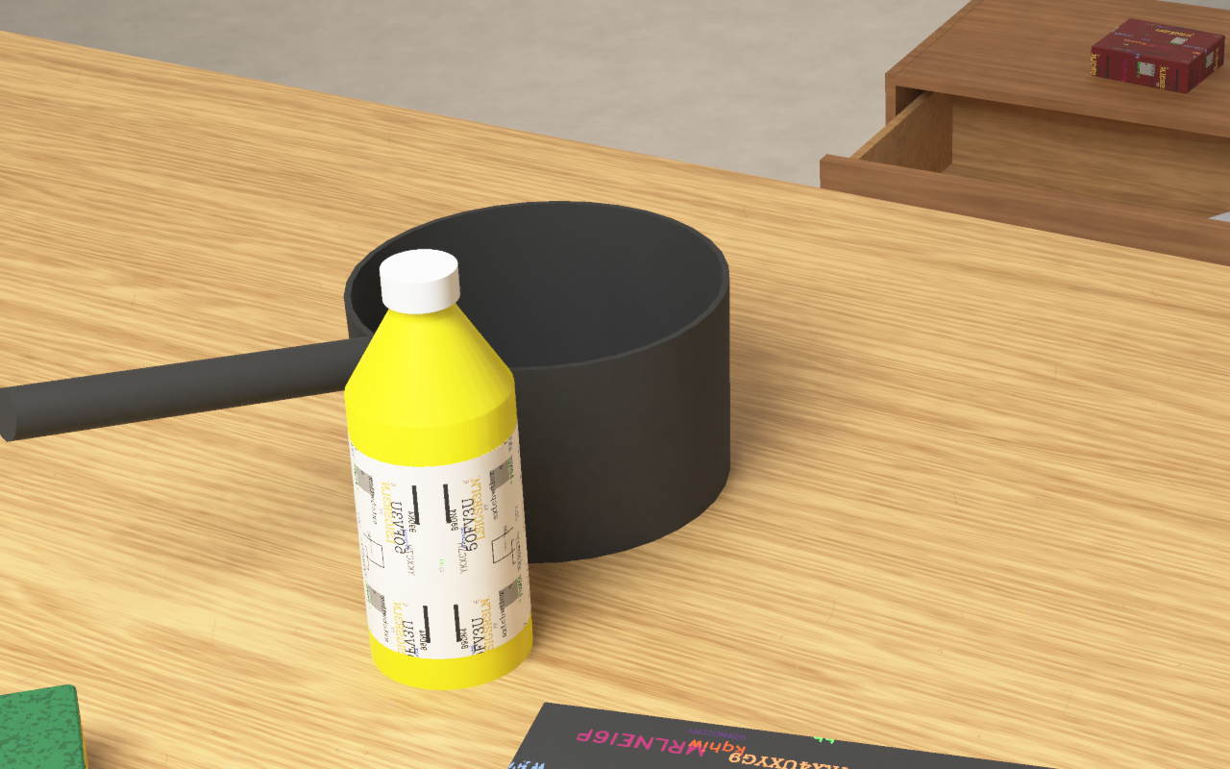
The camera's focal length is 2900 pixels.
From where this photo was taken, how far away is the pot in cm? 137 cm
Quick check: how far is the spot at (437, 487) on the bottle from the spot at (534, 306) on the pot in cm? 26.4 cm
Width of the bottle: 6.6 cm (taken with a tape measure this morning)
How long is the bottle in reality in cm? 18 cm
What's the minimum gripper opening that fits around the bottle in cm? 6.6 cm
